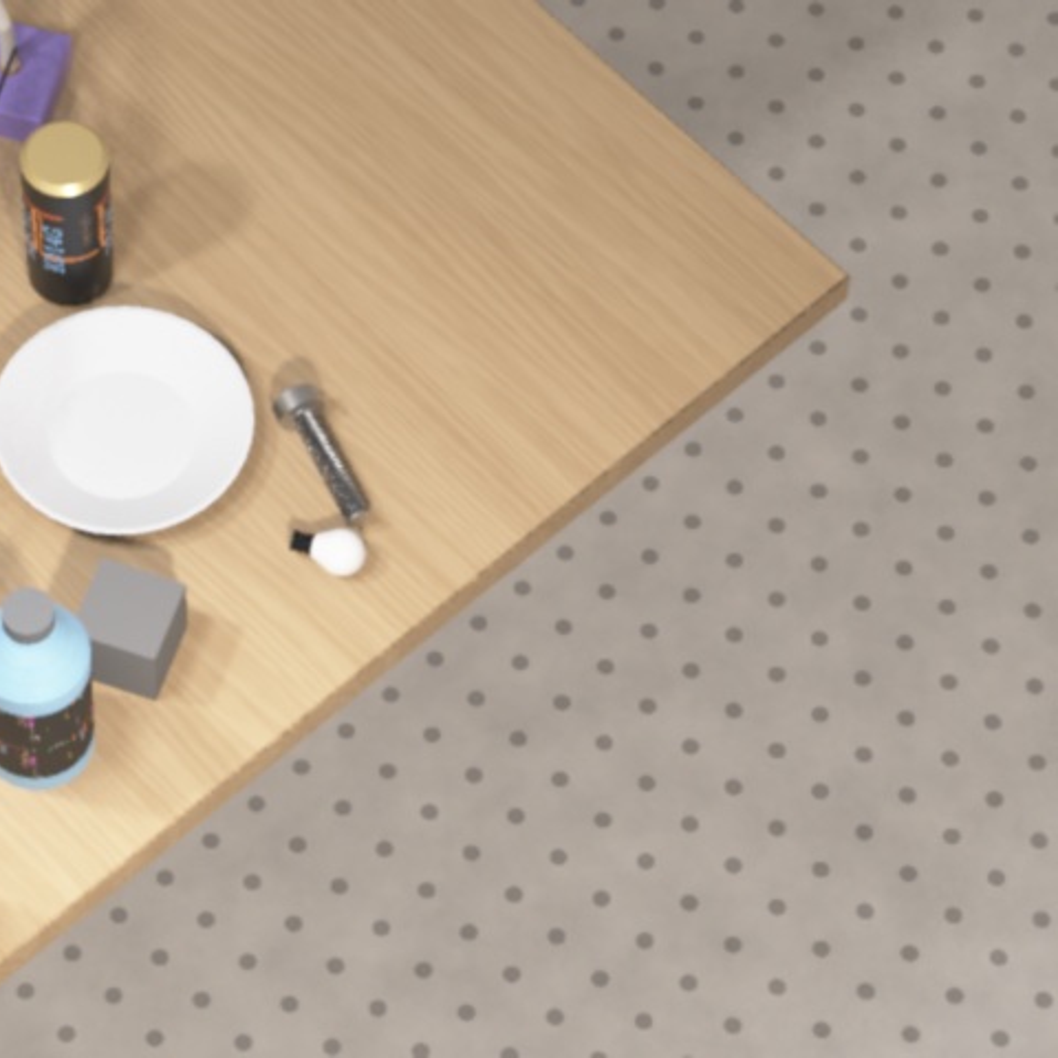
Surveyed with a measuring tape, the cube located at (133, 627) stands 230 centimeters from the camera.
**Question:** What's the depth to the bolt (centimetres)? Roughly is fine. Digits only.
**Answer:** 237

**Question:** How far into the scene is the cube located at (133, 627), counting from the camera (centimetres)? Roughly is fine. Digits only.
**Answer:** 230

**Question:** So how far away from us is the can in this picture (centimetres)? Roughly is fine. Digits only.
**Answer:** 236

